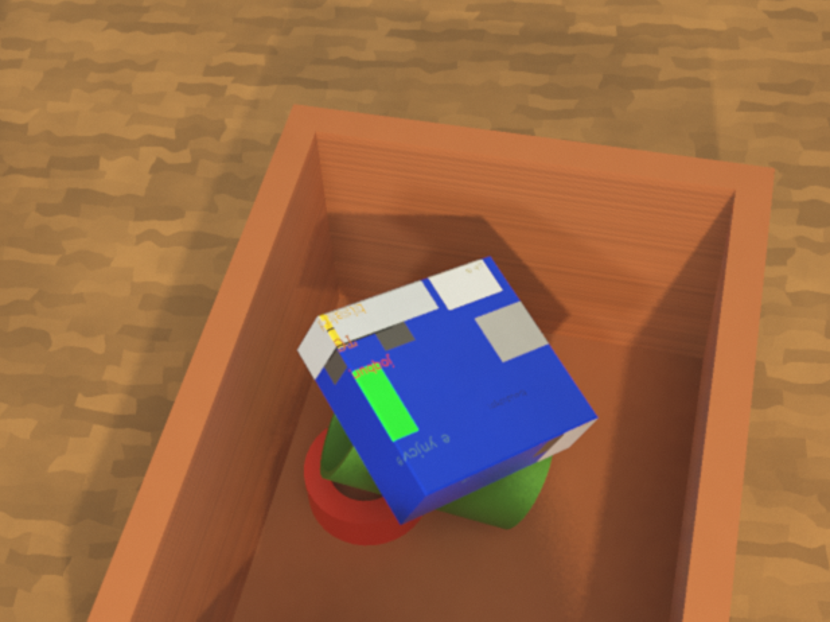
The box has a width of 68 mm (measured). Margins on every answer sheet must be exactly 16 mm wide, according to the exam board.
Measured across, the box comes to 68 mm.
